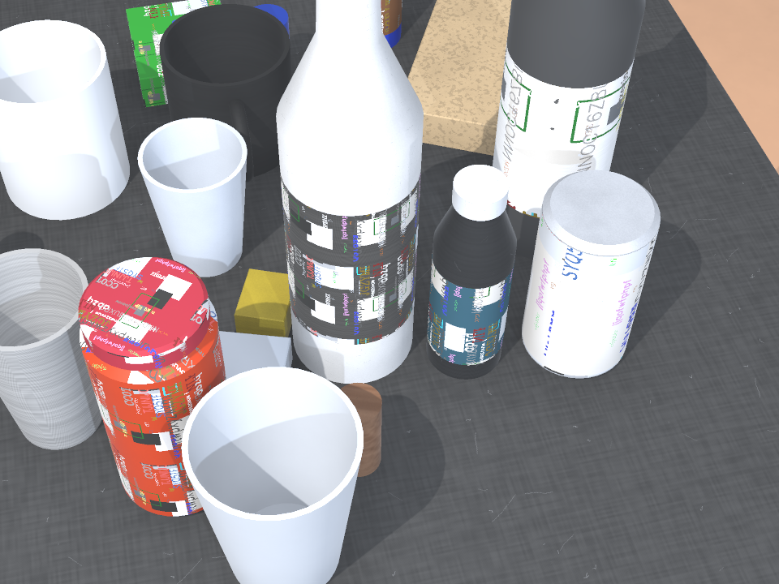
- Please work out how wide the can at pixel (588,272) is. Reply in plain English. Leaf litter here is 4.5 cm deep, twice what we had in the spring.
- Probably around 6.4 cm.
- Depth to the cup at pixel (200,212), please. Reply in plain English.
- 72.7 cm from the camera.
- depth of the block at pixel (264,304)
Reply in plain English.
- About 73.9 cm from the camera.
